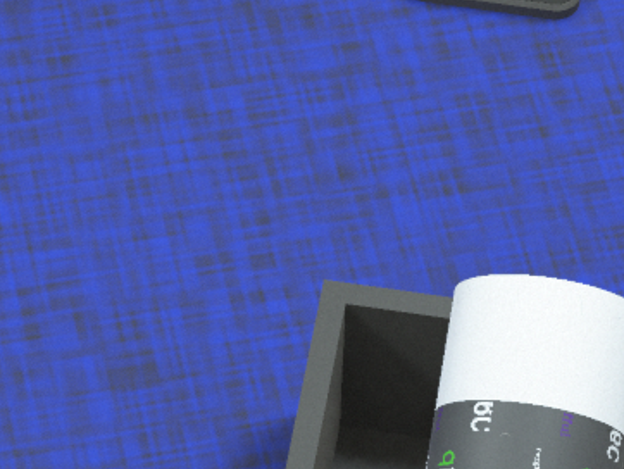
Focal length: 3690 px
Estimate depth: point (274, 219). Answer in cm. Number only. 136
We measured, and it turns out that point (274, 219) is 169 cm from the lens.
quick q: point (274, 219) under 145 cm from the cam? no
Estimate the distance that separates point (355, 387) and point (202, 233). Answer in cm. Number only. 13
